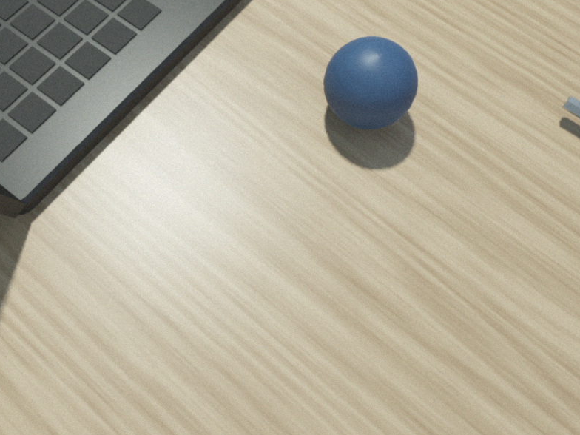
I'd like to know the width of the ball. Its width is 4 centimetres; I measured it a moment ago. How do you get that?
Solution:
Actual size ~ 4.0 cm (from the question)
There's nothing to calculate: the width is 4.0 cm.
